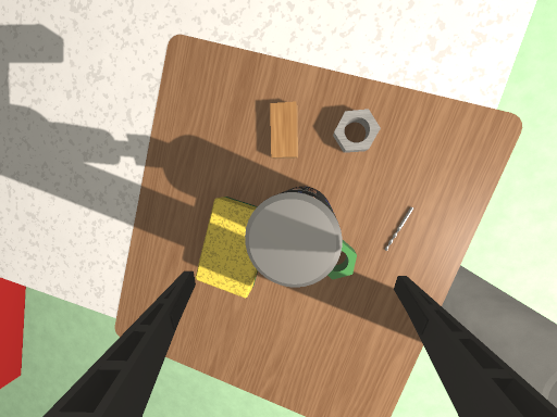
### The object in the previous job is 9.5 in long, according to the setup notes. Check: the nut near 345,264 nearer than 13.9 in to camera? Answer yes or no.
yes

